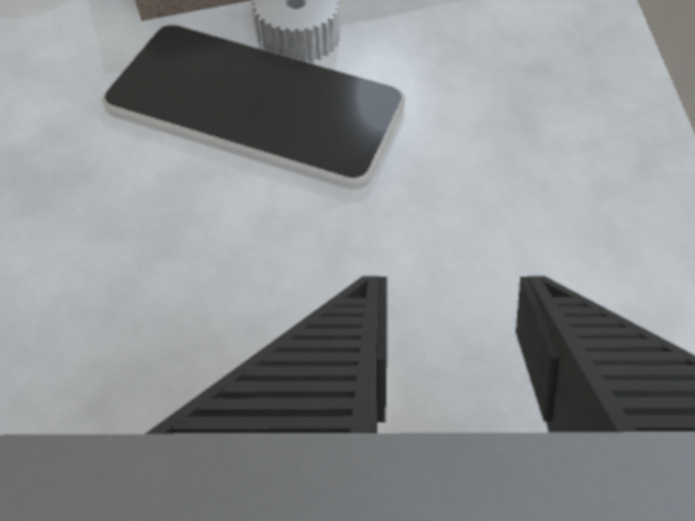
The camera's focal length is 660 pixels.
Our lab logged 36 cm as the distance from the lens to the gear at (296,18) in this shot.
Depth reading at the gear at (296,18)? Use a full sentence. The distance between the lens and the gear at (296,18) is 36 cm.
